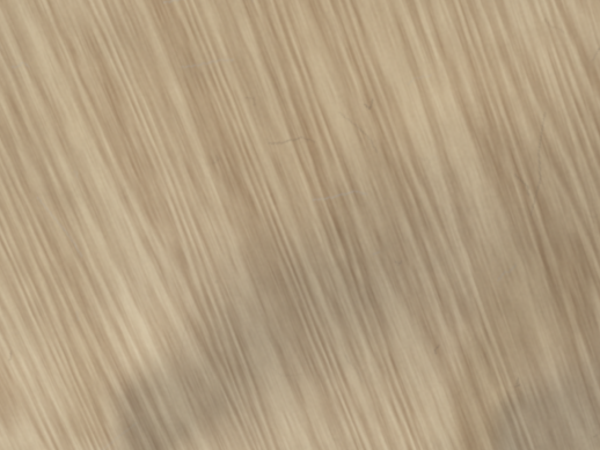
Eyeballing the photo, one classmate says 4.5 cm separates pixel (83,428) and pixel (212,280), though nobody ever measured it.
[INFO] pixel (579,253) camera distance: 15.2 cm
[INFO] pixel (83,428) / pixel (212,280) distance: 5.9 cm
